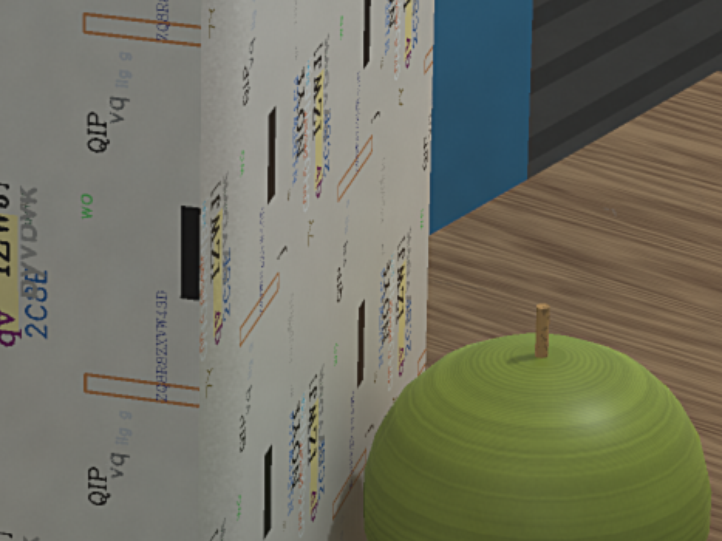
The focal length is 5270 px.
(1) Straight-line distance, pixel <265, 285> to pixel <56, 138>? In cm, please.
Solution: 6.4 centimetres.
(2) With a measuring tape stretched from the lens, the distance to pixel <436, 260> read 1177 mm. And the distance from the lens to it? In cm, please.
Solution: 117.7 centimetres.
